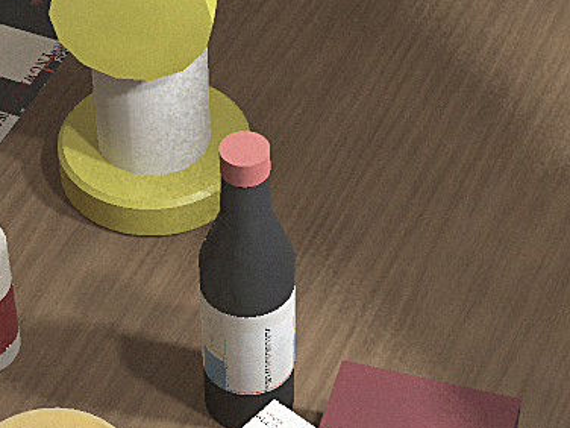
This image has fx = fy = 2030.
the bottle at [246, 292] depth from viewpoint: 1.24 m
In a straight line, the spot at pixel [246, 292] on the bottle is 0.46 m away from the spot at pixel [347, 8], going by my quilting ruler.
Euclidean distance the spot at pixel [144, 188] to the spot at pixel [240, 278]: 0.23 m
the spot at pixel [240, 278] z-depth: 1.23 m
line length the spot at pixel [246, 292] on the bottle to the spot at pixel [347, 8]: 0.46 m
